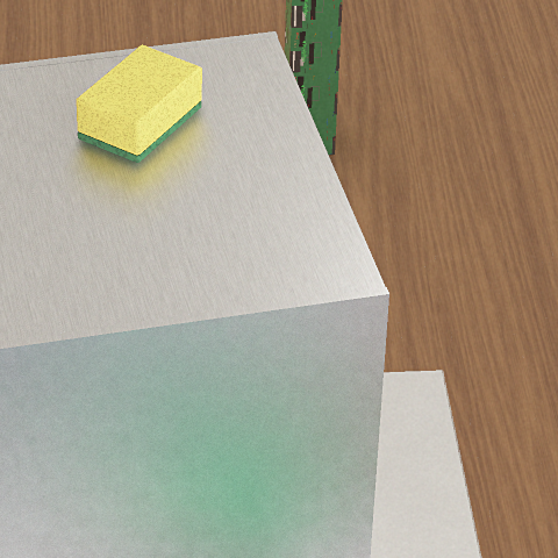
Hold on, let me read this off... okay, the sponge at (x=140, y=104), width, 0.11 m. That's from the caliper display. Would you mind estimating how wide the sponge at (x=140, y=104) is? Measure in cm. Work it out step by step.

True size = 11.0 cm (given)
So the width is 11.0 cm.
